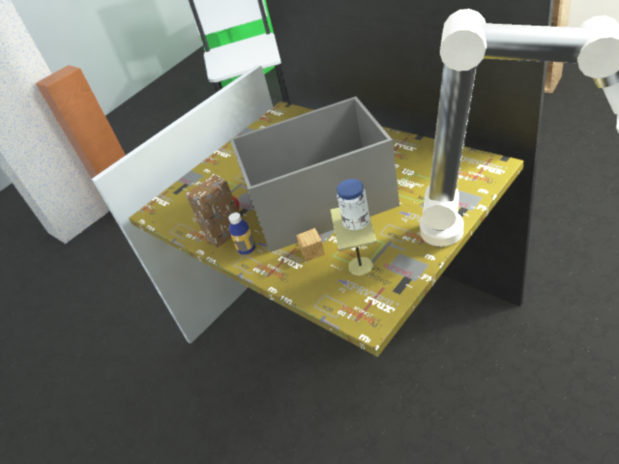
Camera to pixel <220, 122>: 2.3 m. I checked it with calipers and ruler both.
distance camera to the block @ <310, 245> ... 1.61 m
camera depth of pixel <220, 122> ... 2.3 m
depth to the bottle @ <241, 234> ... 1.67 m
